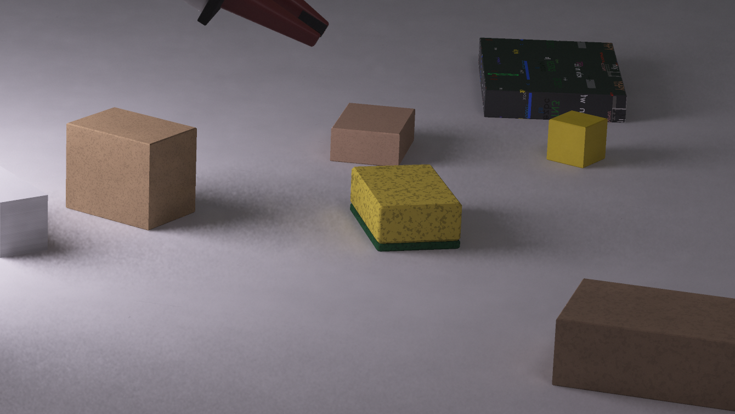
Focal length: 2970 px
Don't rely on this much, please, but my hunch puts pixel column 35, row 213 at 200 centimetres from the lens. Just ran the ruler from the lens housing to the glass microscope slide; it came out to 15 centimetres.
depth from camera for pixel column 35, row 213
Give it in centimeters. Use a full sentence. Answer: Measured from the camera, pixel column 35, row 213 is 216 cm away.
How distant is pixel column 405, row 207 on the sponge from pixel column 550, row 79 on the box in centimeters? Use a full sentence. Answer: Measured in 3D, the distance from pixel column 550, row 79 on the box to pixel column 405, row 207 on the sponge is 41 cm.
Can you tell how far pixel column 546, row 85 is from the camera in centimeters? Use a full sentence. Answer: Along the camera's viewing axis, pixel column 546, row 85 is 255 cm out.
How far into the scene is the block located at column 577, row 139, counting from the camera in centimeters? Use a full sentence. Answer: Measured from the camera, the block located at column 577, row 139 is 241 cm away.
